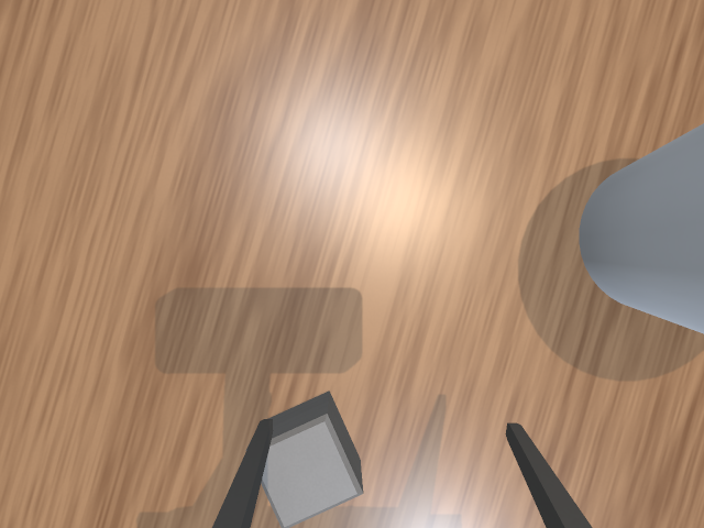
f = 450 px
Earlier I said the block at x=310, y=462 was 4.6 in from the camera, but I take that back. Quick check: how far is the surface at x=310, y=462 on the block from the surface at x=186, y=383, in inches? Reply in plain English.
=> It comes to 2.2 in.
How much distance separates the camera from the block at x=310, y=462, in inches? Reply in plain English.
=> 5.3 in, roughly.
